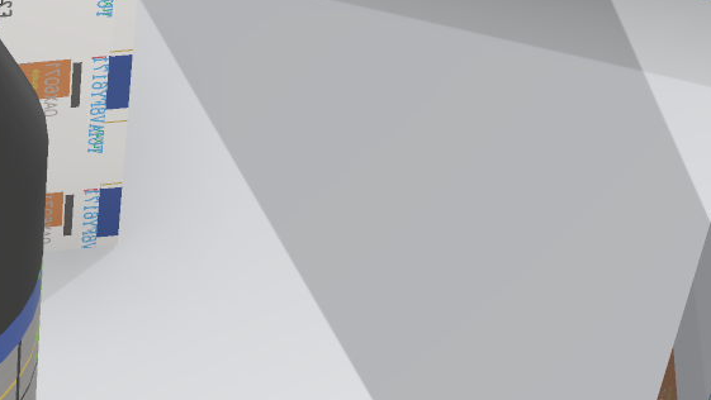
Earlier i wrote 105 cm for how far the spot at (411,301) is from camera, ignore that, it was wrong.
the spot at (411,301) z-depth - 91.5 cm
